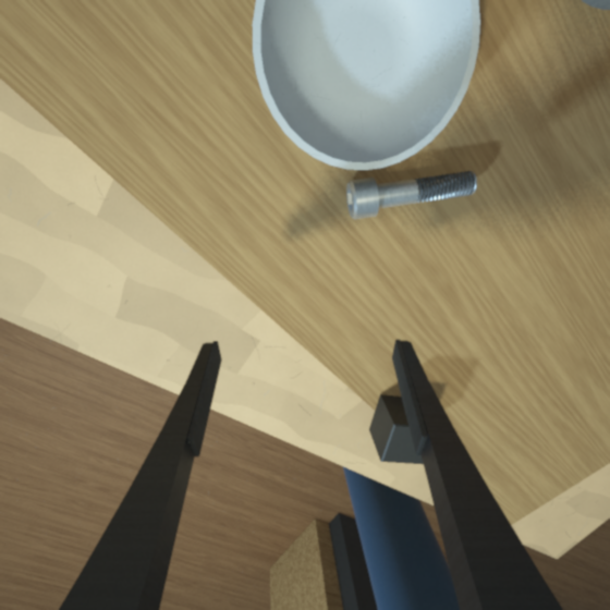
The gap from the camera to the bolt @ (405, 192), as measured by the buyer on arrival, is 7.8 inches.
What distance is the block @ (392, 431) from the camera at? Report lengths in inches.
9.6
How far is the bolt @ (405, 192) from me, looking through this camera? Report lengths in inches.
7.8
